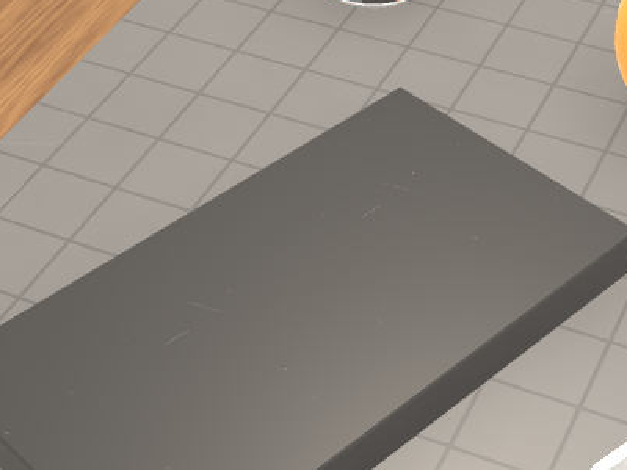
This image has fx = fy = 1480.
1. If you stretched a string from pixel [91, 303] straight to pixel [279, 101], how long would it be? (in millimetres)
about 150 mm
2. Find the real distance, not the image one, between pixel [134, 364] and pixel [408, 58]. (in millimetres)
about 216 mm
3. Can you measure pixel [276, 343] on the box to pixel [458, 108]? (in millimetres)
about 166 mm
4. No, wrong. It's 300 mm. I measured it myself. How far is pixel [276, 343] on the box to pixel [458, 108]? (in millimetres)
300 mm
